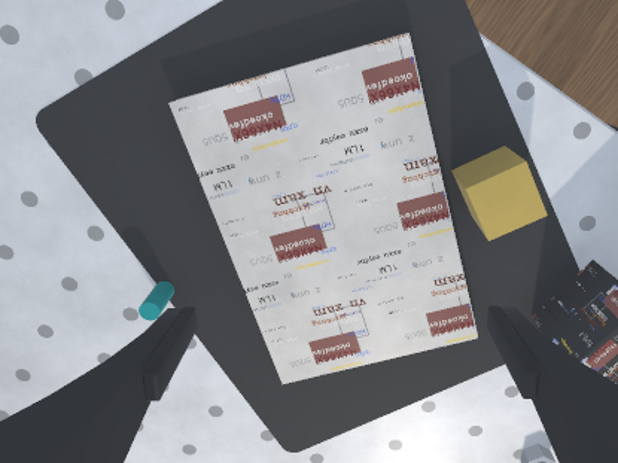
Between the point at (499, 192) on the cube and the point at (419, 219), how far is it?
roughly 0.063 m
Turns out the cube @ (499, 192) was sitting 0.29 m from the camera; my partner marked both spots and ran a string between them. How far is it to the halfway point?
0.145 m
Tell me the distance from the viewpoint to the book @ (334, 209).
roughly 0.333 m
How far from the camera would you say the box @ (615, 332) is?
roughly 0.301 m
